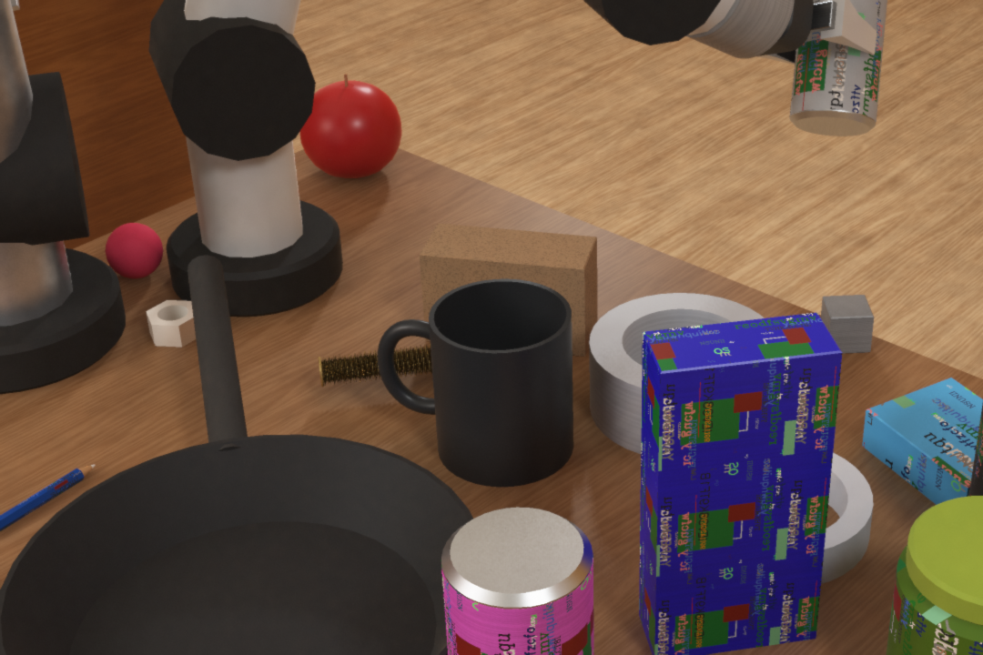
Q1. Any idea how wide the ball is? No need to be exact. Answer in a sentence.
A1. In reality, the ball is 4 centimeters wide.

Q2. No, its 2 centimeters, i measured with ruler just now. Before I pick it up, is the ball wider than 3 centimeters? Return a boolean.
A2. false

